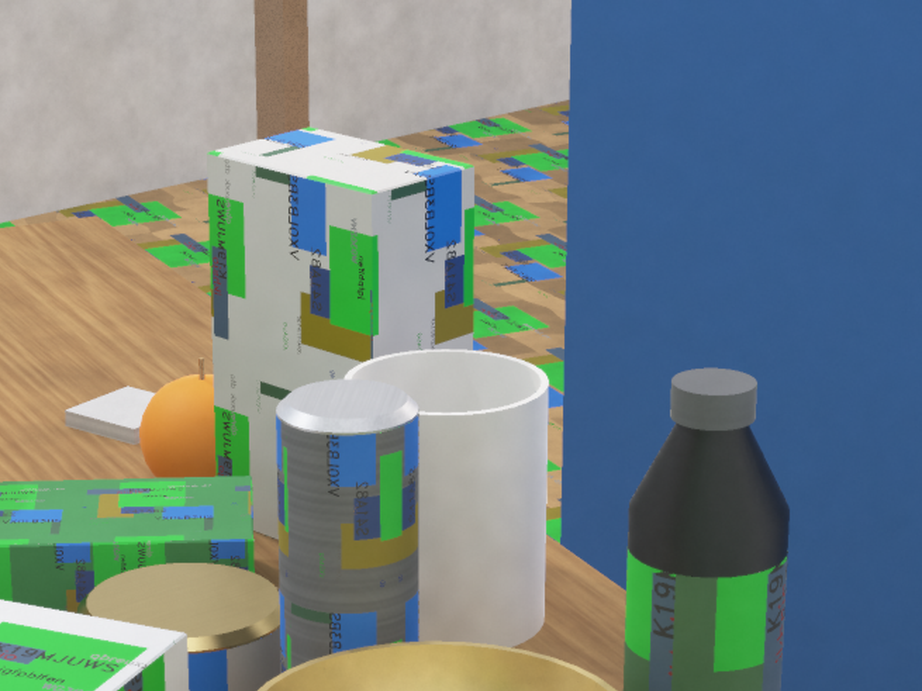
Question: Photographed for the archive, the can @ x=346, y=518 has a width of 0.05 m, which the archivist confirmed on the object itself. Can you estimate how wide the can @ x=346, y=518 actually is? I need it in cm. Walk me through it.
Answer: Real span ≈ 5.0 cm (from the question)
So the width is 5.0 cm.
